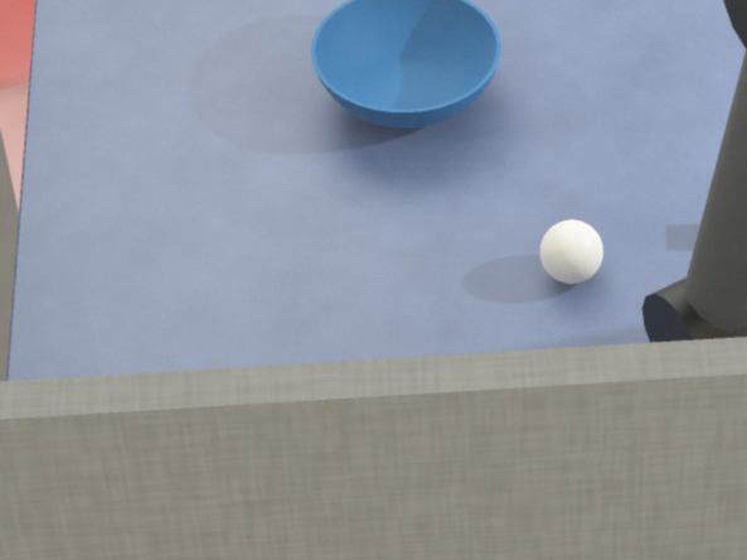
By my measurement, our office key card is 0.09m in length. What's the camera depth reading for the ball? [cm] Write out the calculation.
Physical size: about 4.2 cm
Opposite edges: (541, 252), (602, 252)
Apparent size = 602 - 541 = 61 px
Focal length: about 2620 px
Depth = focal length * physical size / apparent size = 2620 * 4.2 / 61 = 180.4 cm
